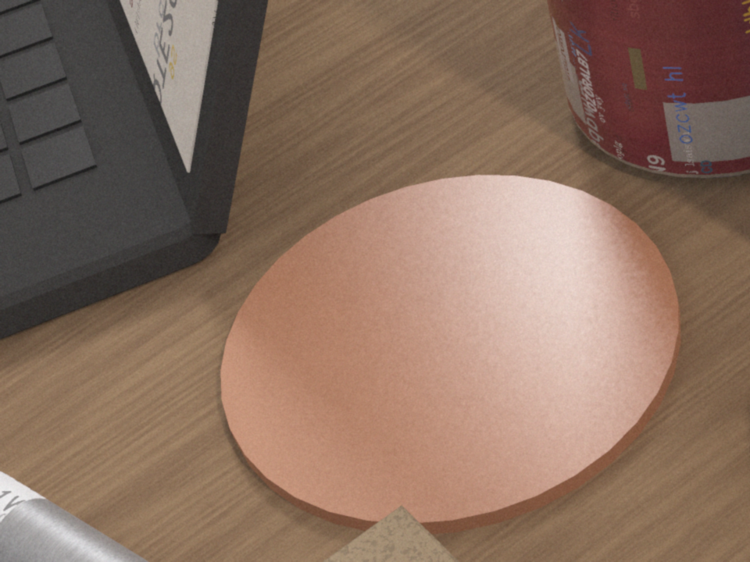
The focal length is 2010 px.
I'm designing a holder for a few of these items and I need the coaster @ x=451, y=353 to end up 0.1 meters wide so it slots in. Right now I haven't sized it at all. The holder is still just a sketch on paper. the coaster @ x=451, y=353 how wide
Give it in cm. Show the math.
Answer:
Depth ≈ 42.9 cm
Edge pixels: (231, 431), (671, 278)
Size in pixels = √((671 − 231)² + (431 − 278)²) = 466 px
True size = depth × size in pixels / focal length = 42.9 × 466 / 2010 = 9.9 cm
